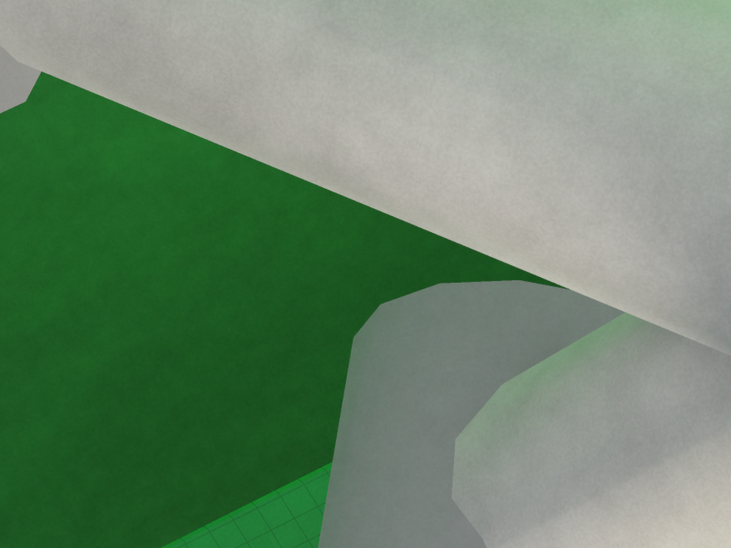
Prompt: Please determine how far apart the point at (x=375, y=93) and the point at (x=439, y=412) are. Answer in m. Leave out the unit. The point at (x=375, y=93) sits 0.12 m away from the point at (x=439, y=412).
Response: 0.12

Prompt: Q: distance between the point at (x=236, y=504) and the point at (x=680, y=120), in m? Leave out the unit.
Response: 0.896

